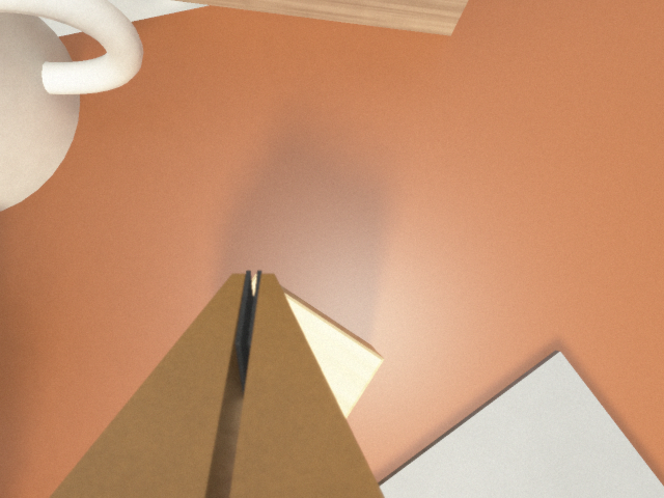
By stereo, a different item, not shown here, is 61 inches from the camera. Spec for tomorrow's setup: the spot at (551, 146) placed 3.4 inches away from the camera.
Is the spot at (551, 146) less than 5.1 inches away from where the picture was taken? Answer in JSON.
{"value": false}
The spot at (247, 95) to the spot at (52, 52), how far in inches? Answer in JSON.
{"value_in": 2.5}
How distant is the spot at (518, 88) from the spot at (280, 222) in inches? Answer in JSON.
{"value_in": 3.8}
